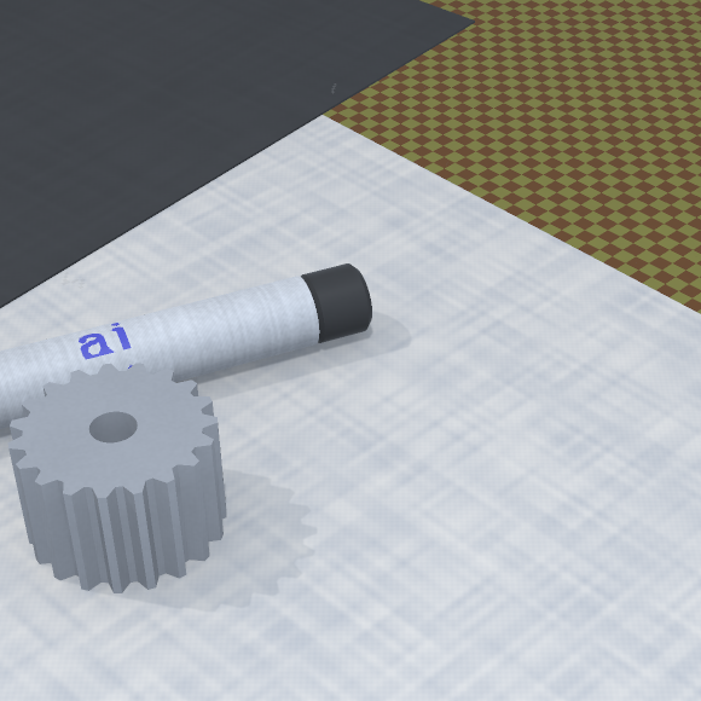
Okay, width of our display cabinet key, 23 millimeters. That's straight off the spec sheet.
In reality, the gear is 30 millimeters wide.
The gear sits 231 millimeters from the camera.
